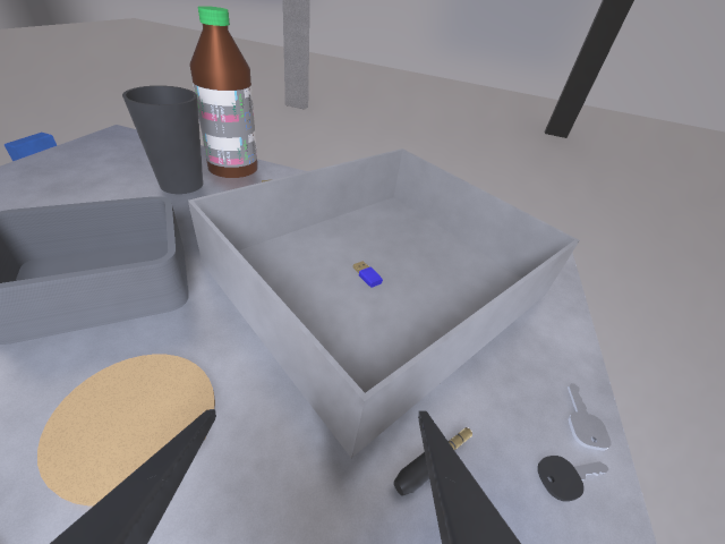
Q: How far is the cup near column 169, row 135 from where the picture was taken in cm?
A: 37.1 cm
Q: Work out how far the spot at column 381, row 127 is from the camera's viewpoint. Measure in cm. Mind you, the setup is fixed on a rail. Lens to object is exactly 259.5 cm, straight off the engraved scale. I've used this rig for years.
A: 259.5 cm
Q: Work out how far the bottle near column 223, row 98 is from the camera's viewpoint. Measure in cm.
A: 40.2 cm
